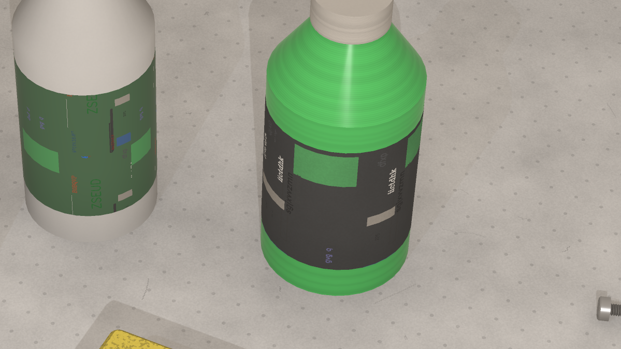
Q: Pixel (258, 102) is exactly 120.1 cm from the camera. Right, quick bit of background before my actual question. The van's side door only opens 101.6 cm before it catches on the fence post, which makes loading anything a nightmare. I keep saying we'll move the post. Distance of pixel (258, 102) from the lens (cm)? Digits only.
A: 120.1
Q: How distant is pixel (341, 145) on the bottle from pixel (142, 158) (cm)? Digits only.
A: 13
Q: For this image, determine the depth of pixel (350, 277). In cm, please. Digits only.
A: 108.4
